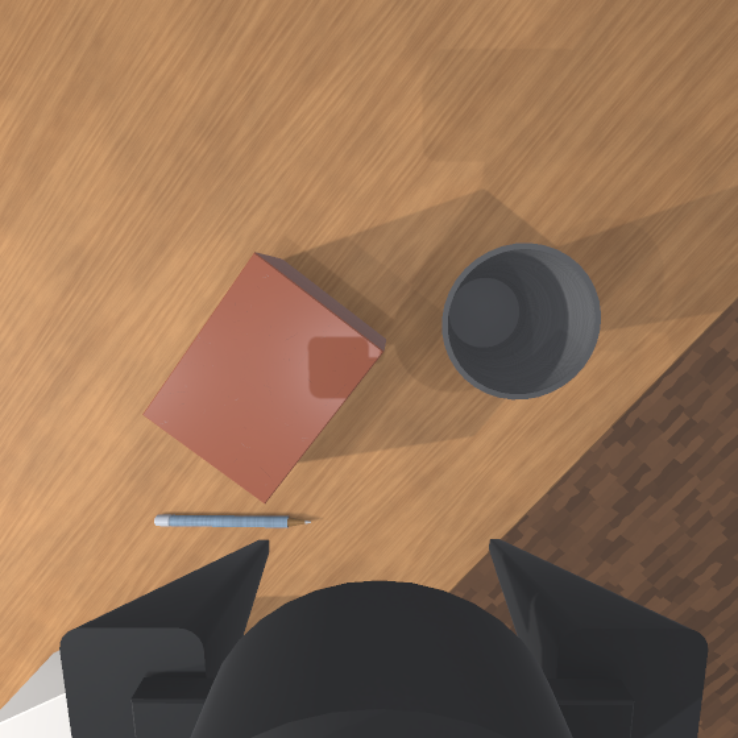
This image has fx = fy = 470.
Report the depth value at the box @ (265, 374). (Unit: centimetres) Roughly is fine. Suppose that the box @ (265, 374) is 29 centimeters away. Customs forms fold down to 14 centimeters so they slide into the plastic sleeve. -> 29
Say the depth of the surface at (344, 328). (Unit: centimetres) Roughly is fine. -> 28
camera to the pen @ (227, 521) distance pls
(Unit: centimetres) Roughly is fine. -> 38
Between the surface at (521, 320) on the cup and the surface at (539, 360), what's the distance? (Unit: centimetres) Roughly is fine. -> 6
